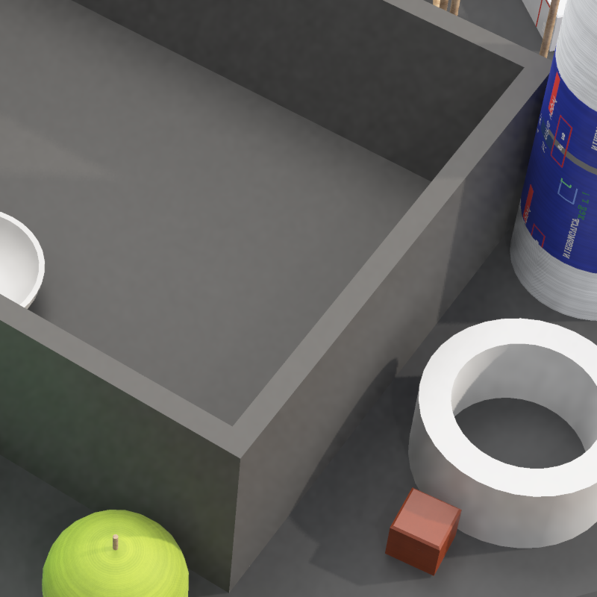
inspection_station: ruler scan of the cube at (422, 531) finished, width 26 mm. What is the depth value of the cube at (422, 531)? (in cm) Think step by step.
True size ≈ 2.6 cm (given)
Edges: (395, 518), (450, 544)
Size in pixels = √((450 − 395)² + (544 − 518)²) = 61 px
Focal length ≈ 2140 px
Depth = focal length × true size ÷ size in pixels = 2140 × 2.6 ÷ 61 = 91.2 cm
